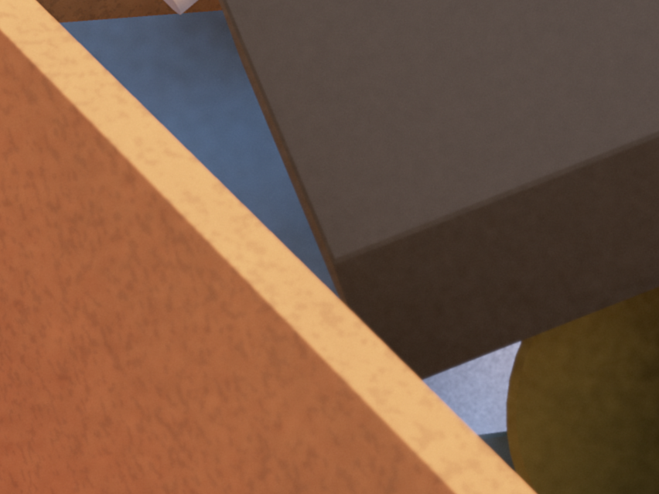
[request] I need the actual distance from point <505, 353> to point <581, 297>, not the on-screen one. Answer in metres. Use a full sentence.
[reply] The 3D distance between point <505, 353> and point <581, 297> comes to 0.071 m.
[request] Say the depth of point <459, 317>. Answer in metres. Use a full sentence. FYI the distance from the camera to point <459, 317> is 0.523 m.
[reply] The depth of point <459, 317> is 0.523 m.
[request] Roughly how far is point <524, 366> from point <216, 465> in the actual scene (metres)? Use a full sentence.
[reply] A straight line from point <524, 366> to point <216, 465> would be 0.137 m long.
